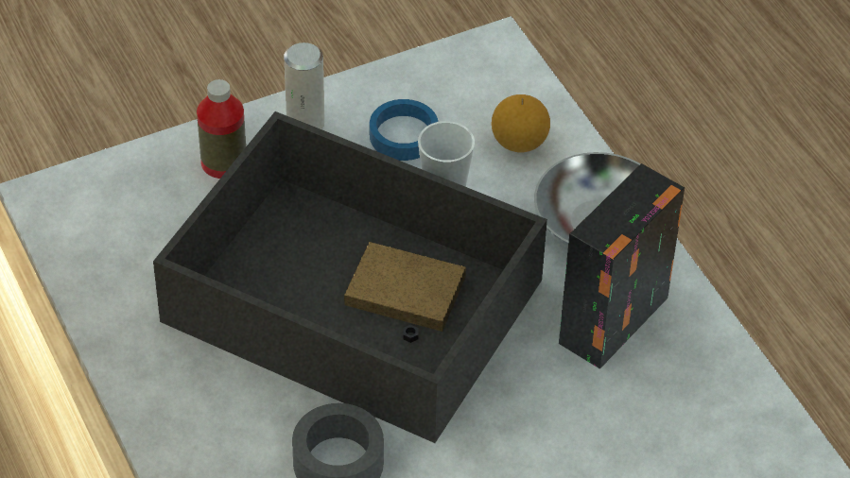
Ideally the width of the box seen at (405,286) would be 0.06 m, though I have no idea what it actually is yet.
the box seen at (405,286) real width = 0.14 m
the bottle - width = 0.06 m
